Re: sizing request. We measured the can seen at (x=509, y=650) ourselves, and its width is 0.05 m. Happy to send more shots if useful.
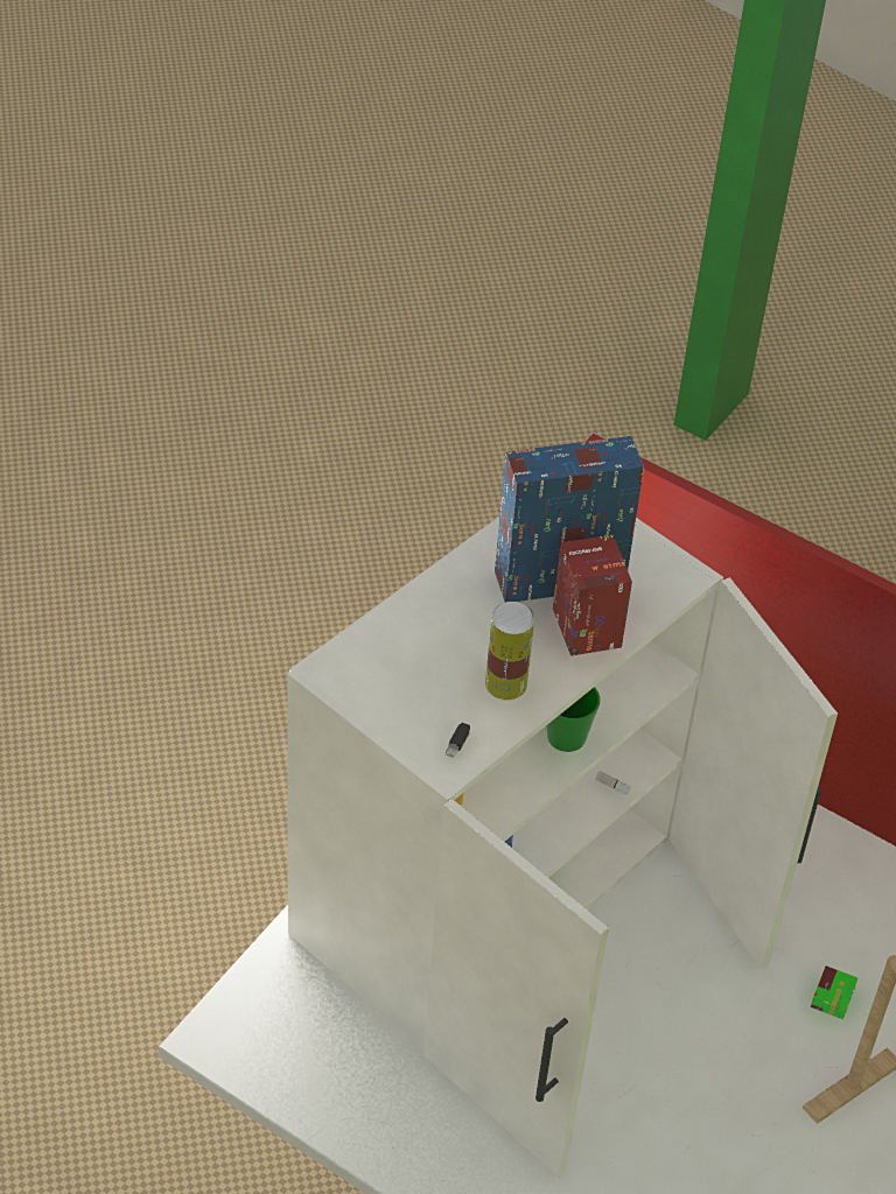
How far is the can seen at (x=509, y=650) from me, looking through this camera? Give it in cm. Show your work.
Actual size = 5.0 cm (your figure)
Opposite edges: (489, 648), (530, 653)
Size in pixels = √((530 − 489)² + (653 − 648)²) = 41 px
Focal length ≈ 2340 px
Depth = focal length × actual size / size in pixels = 2340 × 5.0 / 41 = 285.4 cm
